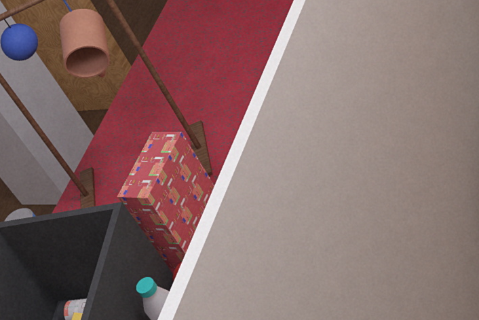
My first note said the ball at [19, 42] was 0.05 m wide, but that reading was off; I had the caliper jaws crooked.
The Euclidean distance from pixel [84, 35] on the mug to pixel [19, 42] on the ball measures 0.12 m.
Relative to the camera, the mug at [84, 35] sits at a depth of 1.66 m.
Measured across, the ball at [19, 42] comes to 0.06 m.
